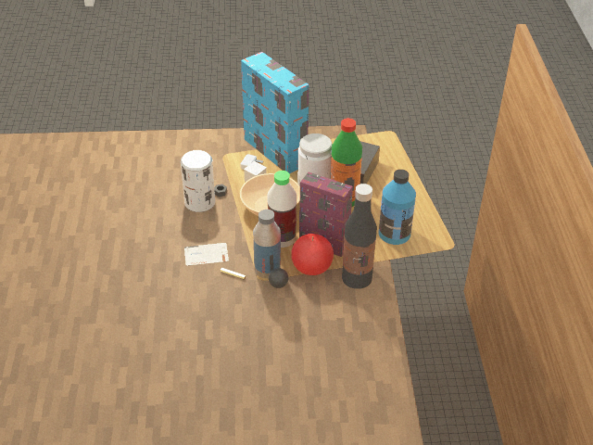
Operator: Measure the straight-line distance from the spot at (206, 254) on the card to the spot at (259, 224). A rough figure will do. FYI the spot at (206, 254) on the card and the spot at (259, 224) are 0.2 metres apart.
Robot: A string stretched from the spot at (206, 254) on the card to the spot at (259, 224) would measure 0.2 metres.
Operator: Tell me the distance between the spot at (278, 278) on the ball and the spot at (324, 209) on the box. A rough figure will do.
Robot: As the crow flies, the spot at (278, 278) on the ball to the spot at (324, 209) on the box is 0.2 metres.
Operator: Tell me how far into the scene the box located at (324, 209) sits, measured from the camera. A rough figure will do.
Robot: Along the camera's viewing axis, the box located at (324, 209) is 2 metres out.
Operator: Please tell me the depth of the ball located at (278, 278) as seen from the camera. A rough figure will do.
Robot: The ball located at (278, 278) has a depth from the camera of 1.9 metres.
